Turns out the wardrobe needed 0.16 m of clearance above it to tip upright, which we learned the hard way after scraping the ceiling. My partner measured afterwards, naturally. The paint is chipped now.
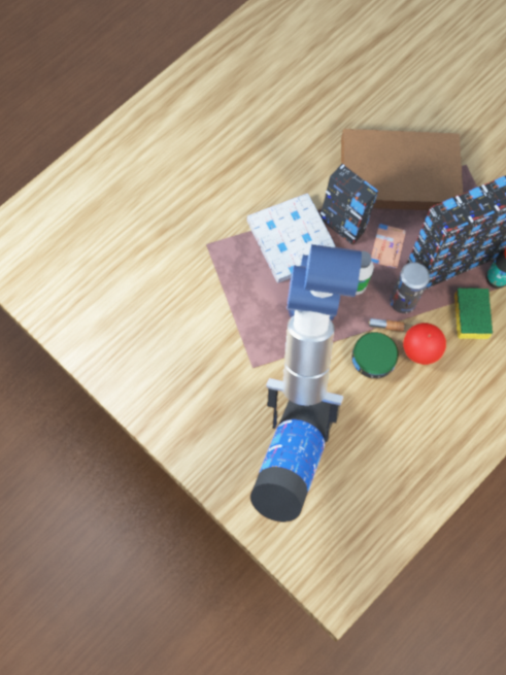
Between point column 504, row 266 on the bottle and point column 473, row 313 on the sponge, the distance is 0.11 m.
